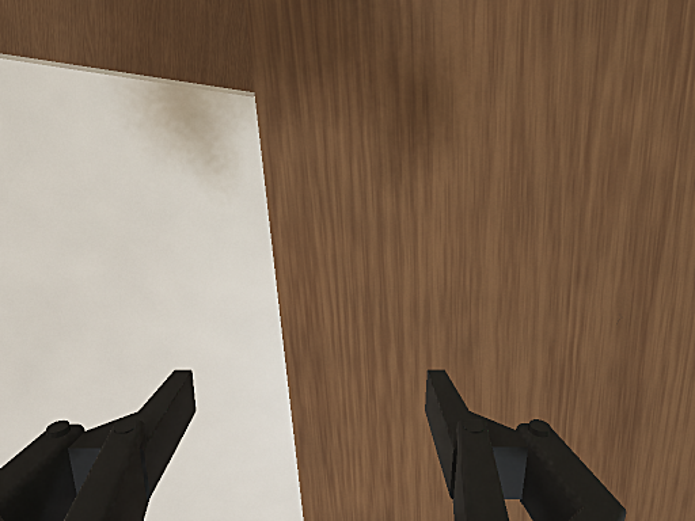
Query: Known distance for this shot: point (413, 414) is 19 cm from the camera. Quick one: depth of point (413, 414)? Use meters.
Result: 0.19
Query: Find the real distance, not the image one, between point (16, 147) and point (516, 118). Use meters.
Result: 0.171
